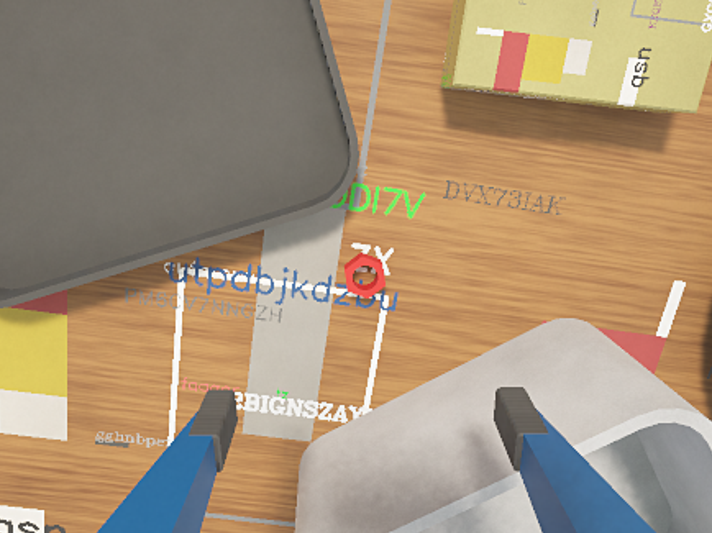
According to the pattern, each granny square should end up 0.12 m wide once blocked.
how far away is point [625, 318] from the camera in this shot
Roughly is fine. Around 0.27 m
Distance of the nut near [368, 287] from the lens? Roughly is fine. Around 0.26 m
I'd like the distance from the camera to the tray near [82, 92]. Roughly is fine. Around 0.24 m
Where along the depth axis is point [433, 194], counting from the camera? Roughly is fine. Around 0.26 m
